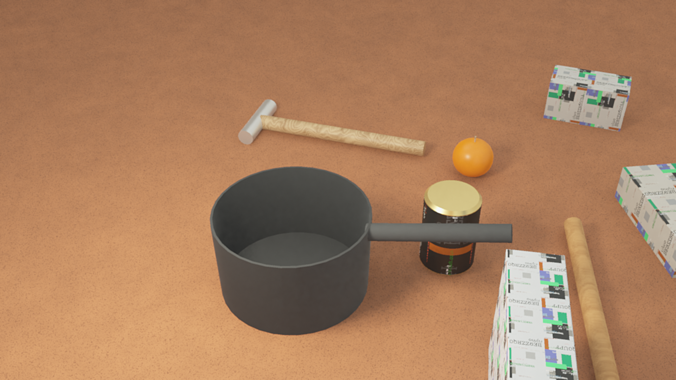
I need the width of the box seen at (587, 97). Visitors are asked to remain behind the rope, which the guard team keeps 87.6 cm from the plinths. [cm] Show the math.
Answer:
Depth ≈ 124.7 cm
Edge pixels: (548, 90), (627, 104)
Span in pixels = √((627 − 548)² + (104 − 90)²) = 80 px
Focal length ≈ 730 px
Physical span = depth × span in pixels / focal length = 124.7 × 80 / 730 = 13.7 cm
